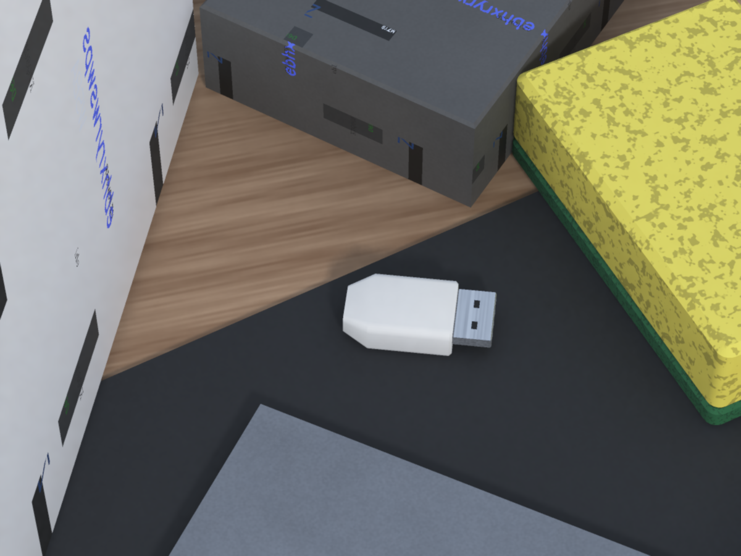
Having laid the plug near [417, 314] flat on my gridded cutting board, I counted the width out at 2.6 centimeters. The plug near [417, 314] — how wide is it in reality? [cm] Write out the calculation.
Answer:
Physical size = 2.6 cm (as stated)
So the width is 2.6 cm.
